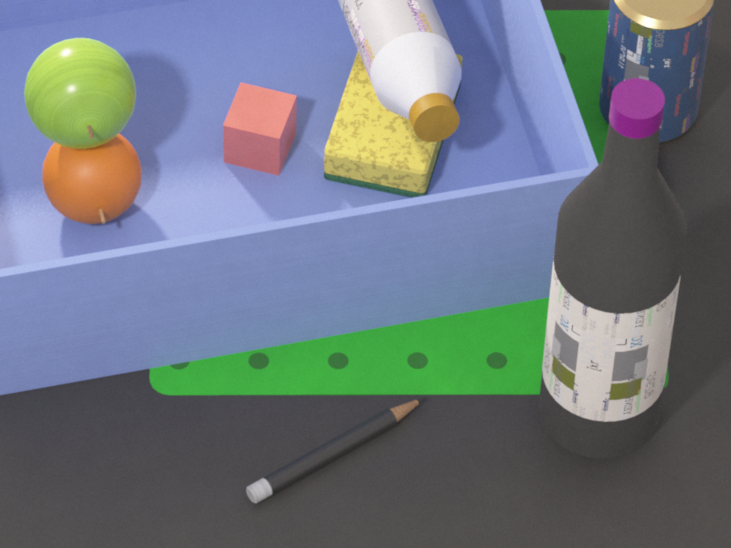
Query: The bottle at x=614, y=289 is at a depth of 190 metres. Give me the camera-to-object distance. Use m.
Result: 190 metres can't be right. It looks like about 2.14 metres.
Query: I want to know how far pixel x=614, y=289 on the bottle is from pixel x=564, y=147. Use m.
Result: 0.2 metres
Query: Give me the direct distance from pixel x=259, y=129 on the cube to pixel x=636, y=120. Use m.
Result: 0.39 metres
